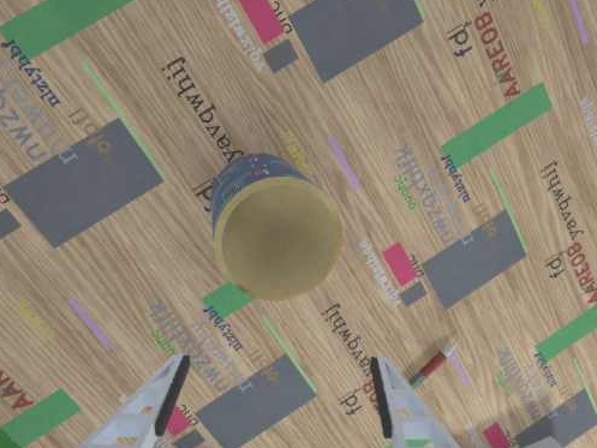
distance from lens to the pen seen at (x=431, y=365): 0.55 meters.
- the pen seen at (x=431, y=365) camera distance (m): 0.55
